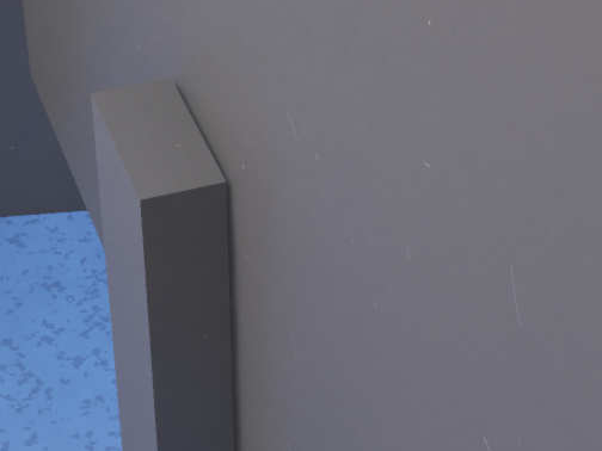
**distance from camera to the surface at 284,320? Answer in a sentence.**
I'd estimate 18.3 in.

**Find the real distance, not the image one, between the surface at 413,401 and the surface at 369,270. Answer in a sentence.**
My estimate is 1.2 in.

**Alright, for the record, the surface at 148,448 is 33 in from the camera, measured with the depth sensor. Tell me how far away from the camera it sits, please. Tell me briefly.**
33 in from the camera.

